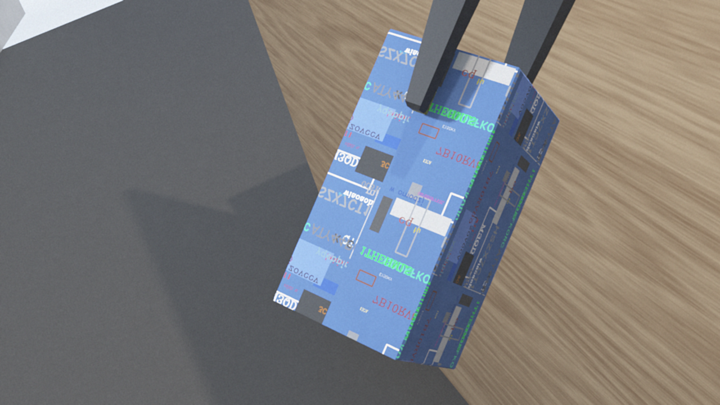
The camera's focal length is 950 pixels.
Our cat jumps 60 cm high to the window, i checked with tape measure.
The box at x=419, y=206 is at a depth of 38 cm.
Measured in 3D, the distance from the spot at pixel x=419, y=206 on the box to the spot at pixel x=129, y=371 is 191 cm.
